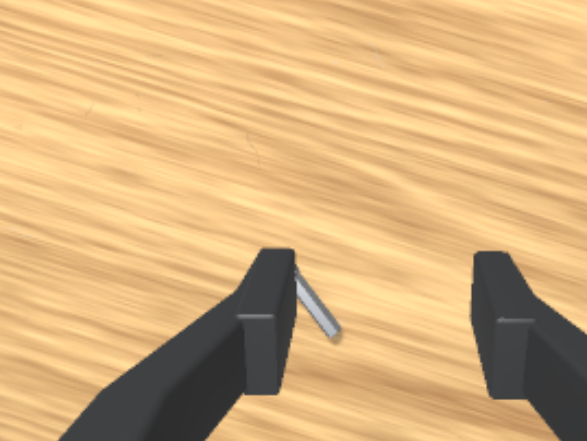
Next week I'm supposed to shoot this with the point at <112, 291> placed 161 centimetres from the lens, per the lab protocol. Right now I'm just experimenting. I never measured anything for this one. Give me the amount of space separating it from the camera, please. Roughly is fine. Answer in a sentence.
It's 32 centimetres away.

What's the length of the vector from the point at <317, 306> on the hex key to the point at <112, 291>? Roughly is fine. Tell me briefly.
Just about 10 centimetres.

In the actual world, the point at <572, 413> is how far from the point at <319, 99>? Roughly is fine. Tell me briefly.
19 centimetres or so.

